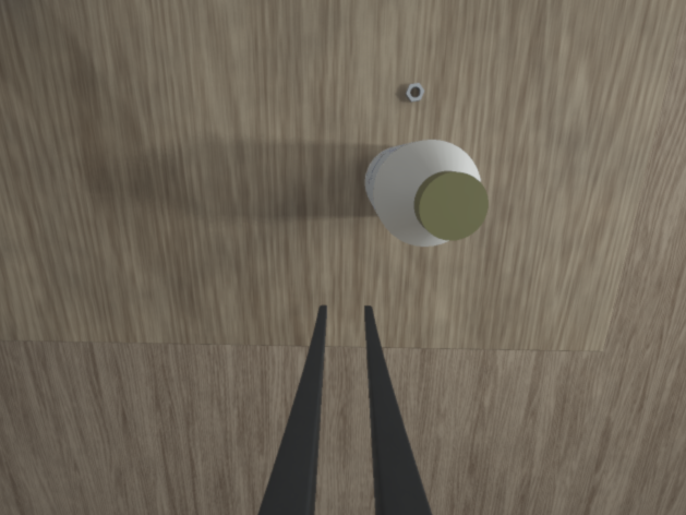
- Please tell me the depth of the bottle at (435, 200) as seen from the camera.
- approx. 0.154 metres
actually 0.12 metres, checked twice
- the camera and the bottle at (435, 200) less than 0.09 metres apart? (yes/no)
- no
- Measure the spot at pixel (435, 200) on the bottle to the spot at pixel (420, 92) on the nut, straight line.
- approx. 0.137 metres
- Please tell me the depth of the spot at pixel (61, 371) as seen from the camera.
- approx. 0.915 metres
